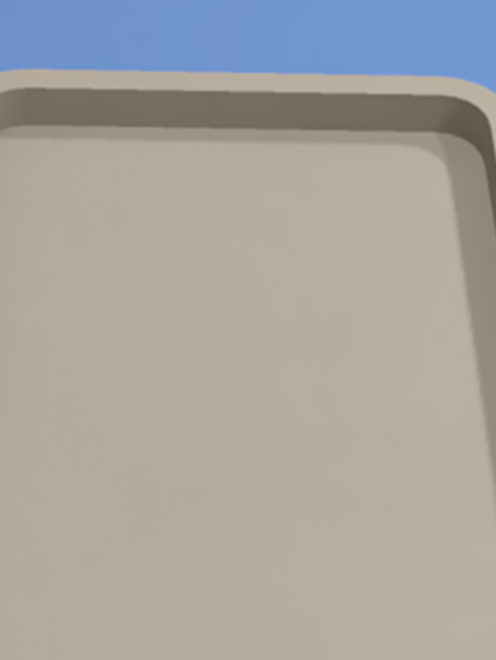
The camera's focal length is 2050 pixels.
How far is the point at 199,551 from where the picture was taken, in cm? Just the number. 38.6
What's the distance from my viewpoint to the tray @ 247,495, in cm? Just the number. 39.6
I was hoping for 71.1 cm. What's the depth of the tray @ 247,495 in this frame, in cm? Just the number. 39.6
